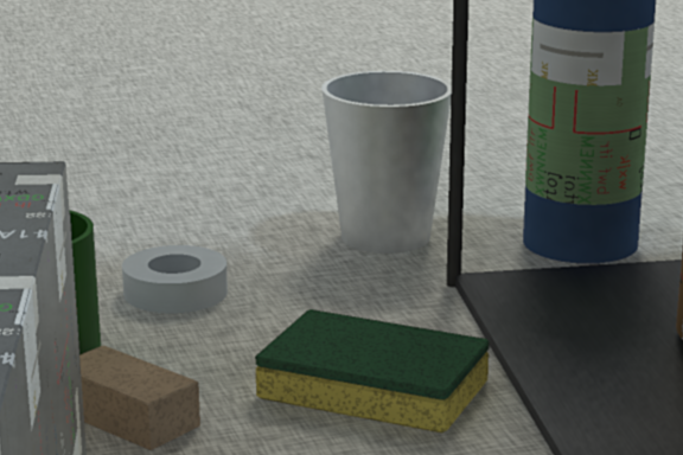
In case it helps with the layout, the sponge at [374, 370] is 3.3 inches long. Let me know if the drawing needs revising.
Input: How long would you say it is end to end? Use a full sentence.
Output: Along its longest axis, the sponge at [374, 370] measures 3.3 inches.
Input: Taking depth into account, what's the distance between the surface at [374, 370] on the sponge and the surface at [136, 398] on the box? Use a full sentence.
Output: Taking depth into account, the surface at [374, 370] on the sponge and the surface at [136, 398] on the box are 3.4 inches apart.
